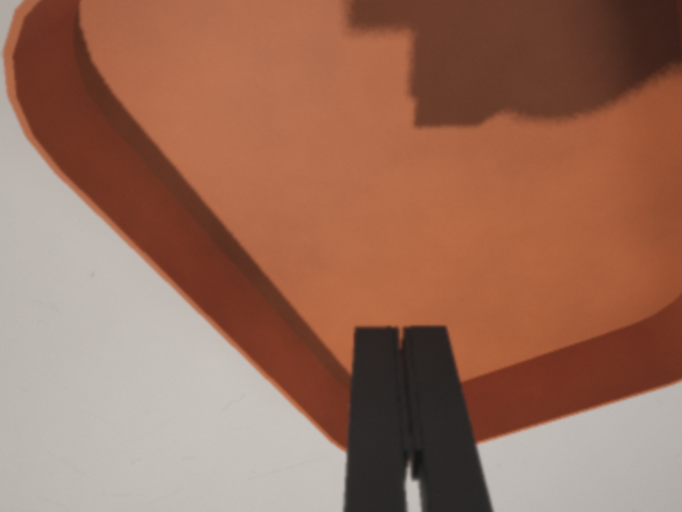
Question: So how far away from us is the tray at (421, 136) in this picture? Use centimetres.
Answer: 18cm from the camera.

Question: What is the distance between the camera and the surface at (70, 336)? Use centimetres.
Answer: Close to 25cm.

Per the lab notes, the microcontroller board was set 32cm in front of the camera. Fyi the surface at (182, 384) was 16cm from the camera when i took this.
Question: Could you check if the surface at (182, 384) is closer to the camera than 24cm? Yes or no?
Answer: Yes.

